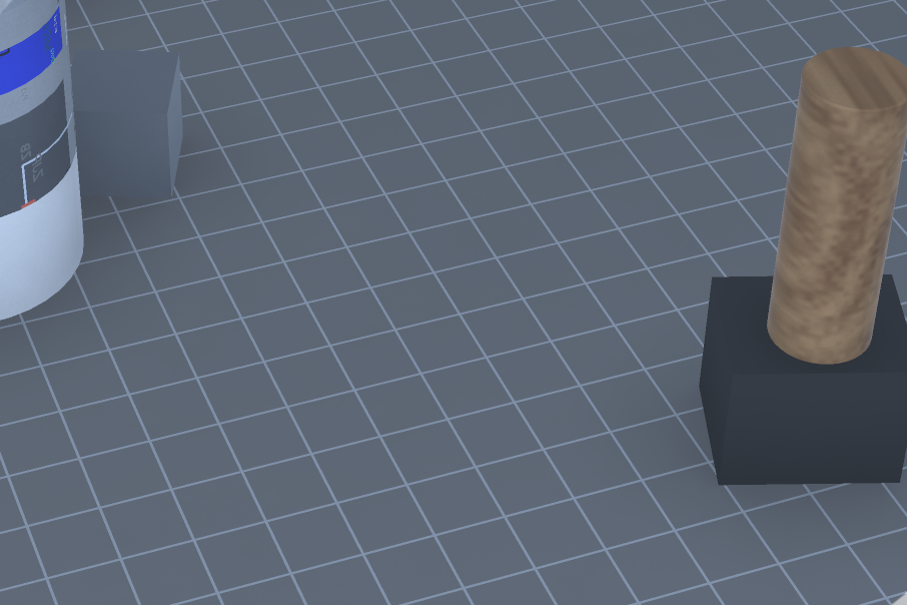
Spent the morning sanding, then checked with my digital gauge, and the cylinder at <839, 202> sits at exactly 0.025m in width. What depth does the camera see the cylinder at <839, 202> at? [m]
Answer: About 0.595m
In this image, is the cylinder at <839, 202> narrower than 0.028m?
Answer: Yes
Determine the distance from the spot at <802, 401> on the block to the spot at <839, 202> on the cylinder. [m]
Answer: About 0.06m
